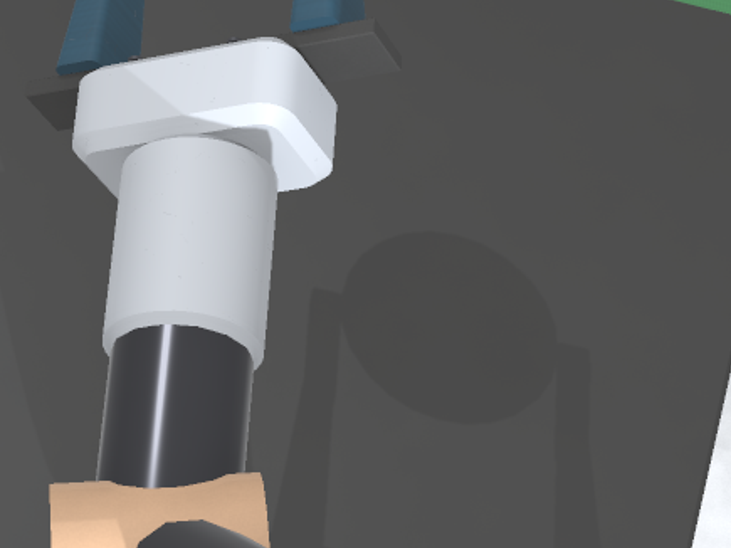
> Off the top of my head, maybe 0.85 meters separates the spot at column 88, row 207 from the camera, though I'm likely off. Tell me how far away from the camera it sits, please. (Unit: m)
1.073 meters
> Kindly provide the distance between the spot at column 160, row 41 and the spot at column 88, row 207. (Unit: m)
0.081 meters
